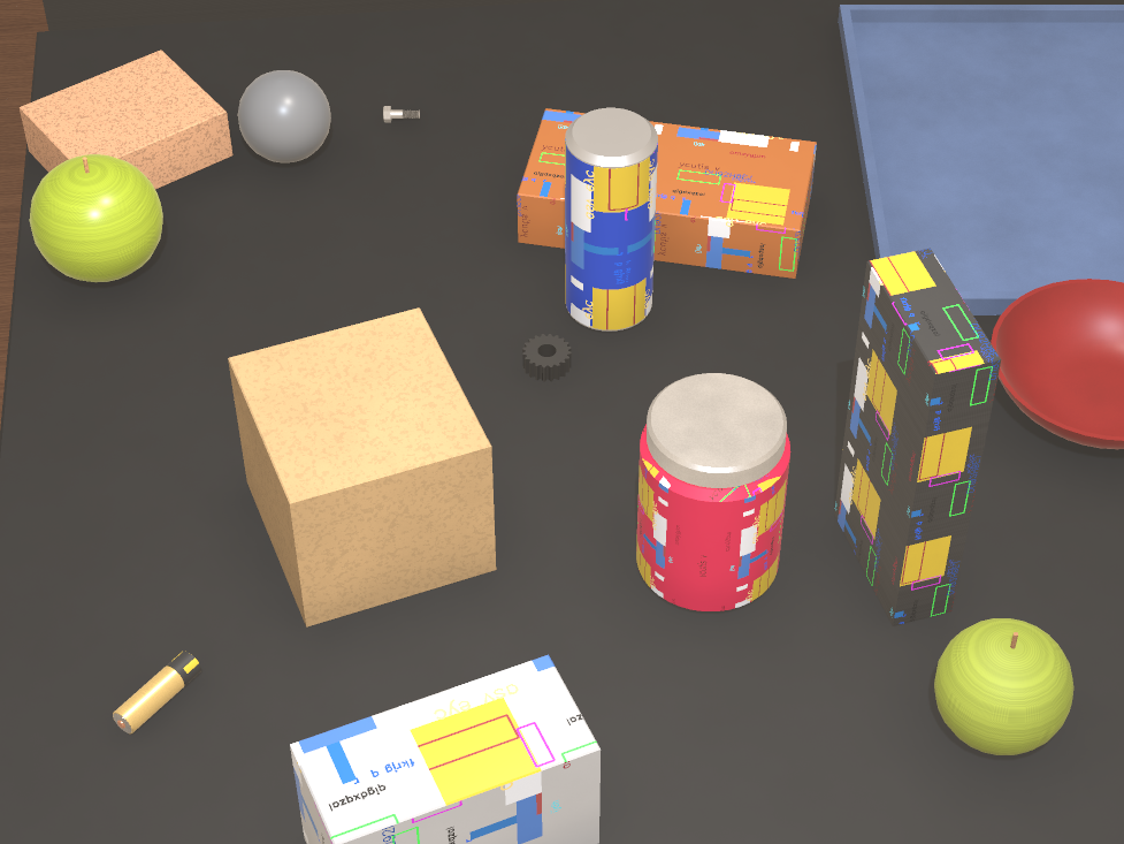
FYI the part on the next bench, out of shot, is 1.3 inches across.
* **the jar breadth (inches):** 3
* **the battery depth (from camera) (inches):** 44
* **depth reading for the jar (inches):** 44
